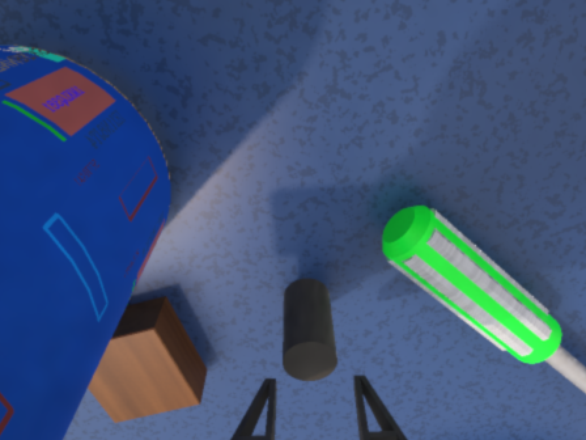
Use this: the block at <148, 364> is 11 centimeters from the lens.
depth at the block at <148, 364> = 11 centimeters
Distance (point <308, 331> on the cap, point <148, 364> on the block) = 4.2 centimeters
